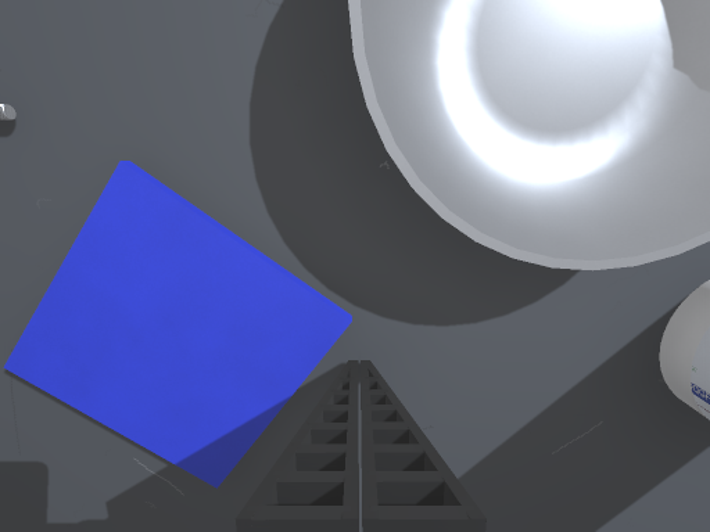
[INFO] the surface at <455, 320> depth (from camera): 15.1 centimeters
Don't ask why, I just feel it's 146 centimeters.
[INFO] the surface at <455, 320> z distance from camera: 15.1 centimeters
